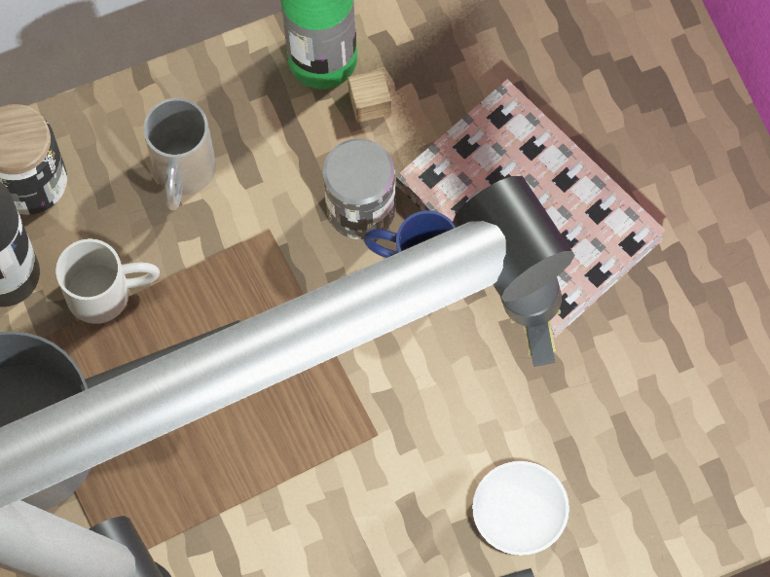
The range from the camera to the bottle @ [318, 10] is 2.65 m.
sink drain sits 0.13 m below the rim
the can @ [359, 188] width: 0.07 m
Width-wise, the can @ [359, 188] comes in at 0.07 m.
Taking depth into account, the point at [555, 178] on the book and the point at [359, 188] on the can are 0.22 m apart.
